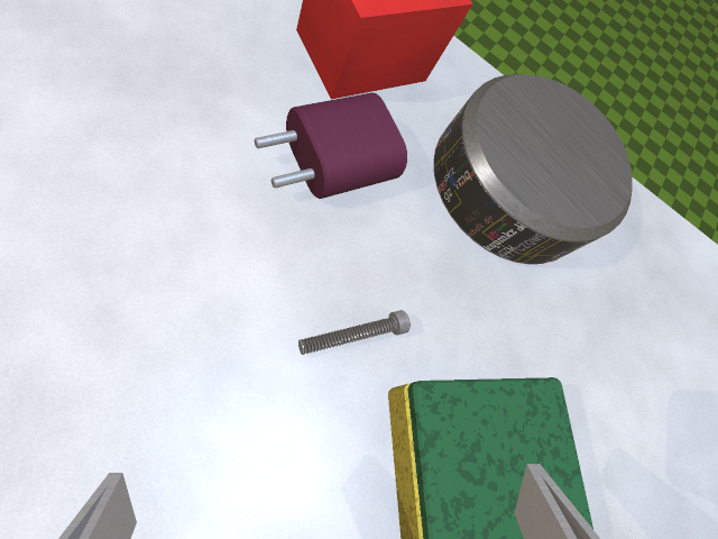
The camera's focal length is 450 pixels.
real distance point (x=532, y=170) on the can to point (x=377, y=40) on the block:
8.5 centimeters.
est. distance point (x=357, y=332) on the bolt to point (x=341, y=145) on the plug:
7.4 centimeters.
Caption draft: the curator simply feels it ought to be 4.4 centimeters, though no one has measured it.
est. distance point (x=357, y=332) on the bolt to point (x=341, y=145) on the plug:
7.4 centimeters.
